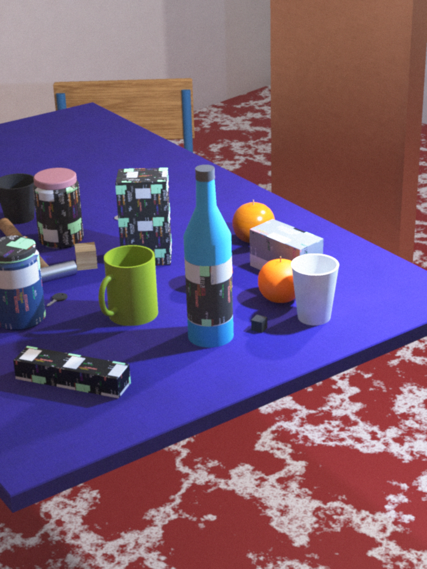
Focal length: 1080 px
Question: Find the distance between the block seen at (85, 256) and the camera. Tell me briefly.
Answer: The camera is 6.7ft from the block seen at (85, 256).

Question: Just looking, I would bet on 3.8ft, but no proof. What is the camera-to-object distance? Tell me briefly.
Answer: That's 6.7ft.

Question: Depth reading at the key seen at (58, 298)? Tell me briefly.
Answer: I'd say 6.4ft.

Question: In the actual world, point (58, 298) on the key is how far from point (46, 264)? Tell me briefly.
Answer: About 0.3ft.

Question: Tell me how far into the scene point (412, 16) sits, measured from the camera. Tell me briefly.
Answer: Point (412, 16) sits about 10.3ft away.

